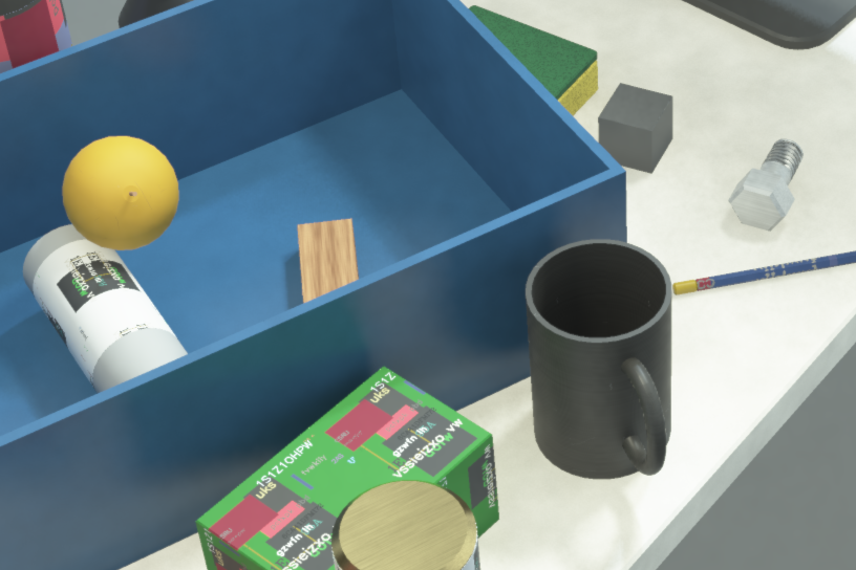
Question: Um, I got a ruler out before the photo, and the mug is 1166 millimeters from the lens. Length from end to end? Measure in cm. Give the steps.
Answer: Depth ≈ 116.6 cm (from the question)
Opposite edges: (598, 239), (598, 479)
Size in pixels = 479 - 239 = 240 px
Focal length ≈ 2230 px
Real size = depth * size in pixels / focal length = 116.6 * 240 / 2230 = 12.5 cm
